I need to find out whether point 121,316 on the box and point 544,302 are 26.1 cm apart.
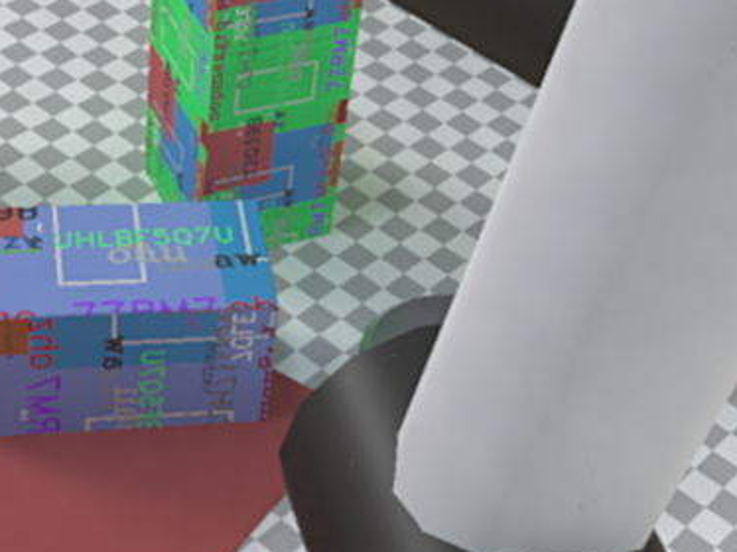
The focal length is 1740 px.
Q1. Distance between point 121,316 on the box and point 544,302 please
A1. approx. 32.2 cm

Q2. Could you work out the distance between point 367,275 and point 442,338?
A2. approx. 38.2 cm

